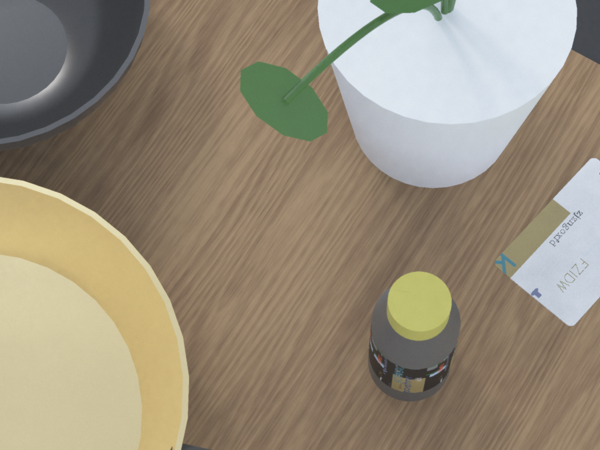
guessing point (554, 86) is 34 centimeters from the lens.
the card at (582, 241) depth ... 86 centimeters
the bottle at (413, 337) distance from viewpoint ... 76 centimeters
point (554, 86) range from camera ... 90 centimeters
